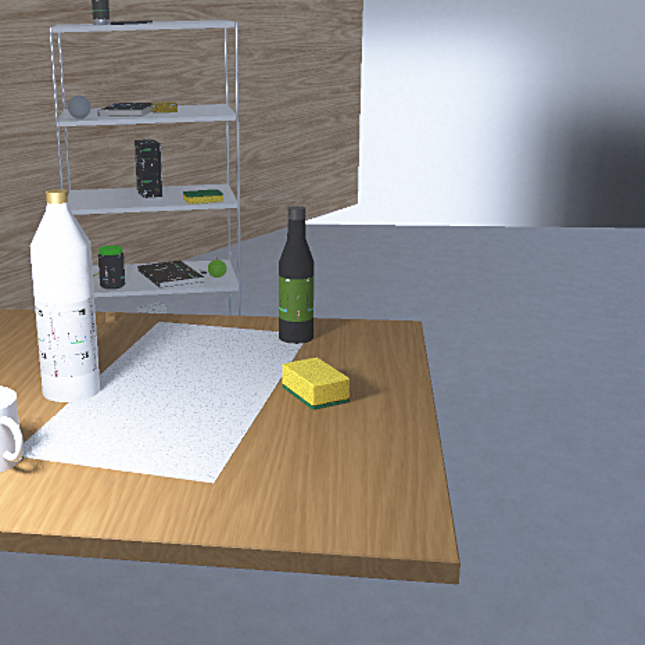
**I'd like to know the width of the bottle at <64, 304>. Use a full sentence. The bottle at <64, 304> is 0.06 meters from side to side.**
Measured across, the bottle at <64, 304> comes to 0.06 meters.

